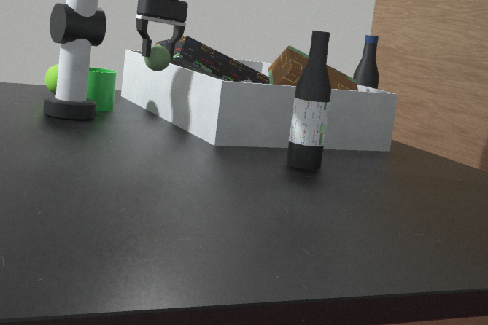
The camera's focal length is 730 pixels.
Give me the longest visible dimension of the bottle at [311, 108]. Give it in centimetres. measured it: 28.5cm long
28.5cm.
